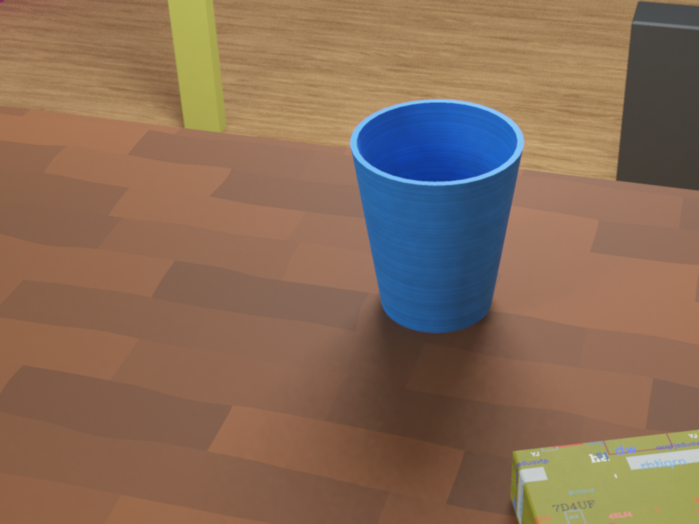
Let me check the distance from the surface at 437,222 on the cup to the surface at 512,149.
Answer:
6 centimetres
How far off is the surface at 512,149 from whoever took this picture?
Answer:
60.7 centimetres
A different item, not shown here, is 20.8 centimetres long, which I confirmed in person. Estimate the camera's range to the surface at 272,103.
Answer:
283.6 centimetres
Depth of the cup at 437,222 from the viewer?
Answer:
58 centimetres
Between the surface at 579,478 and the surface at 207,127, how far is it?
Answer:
228.6 centimetres
